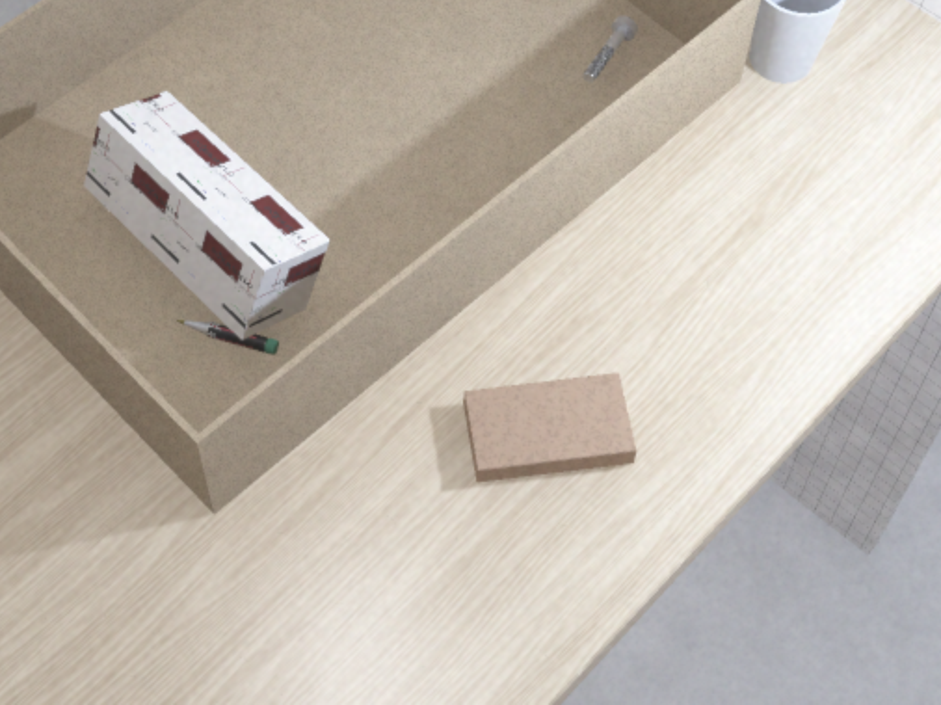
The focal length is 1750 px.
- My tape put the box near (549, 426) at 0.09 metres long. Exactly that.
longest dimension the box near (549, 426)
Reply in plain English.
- Using the given value, 0.09 metres.
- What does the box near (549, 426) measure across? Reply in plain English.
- 0.05 metres
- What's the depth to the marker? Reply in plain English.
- It's 1.02 metres away.
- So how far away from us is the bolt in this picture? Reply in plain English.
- The camera is 1.14 metres from the bolt.
